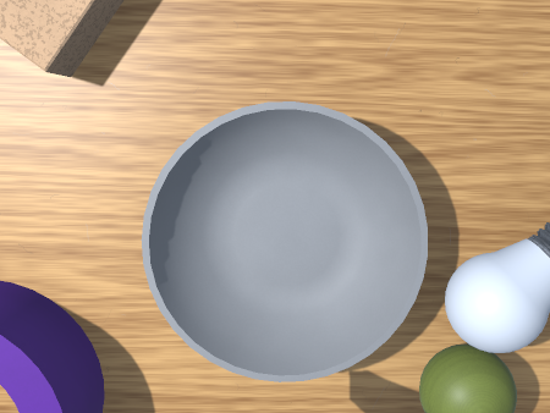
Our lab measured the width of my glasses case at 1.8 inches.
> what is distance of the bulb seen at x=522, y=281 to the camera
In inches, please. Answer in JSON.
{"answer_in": 9.4}
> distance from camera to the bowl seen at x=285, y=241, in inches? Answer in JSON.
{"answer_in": 10.7}
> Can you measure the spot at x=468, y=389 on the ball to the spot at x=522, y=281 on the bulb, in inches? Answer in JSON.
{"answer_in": 2}
